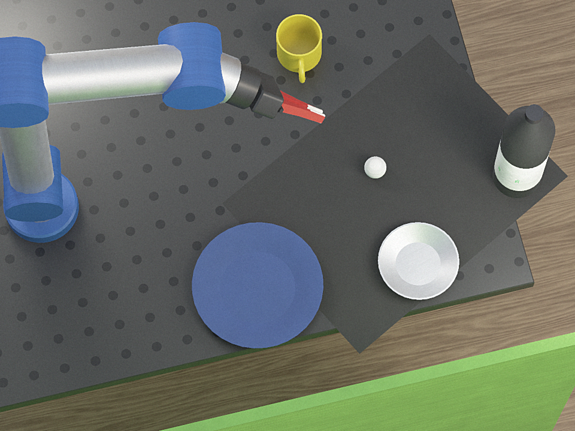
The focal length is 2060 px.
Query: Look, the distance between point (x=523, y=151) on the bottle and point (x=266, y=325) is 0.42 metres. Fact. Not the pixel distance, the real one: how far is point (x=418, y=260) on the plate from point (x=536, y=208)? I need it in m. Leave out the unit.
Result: 0.79
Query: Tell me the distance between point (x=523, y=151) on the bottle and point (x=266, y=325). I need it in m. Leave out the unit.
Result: 0.42
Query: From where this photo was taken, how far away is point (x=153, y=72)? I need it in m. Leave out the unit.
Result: 2.46
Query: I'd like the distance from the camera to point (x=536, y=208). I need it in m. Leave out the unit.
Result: 3.54
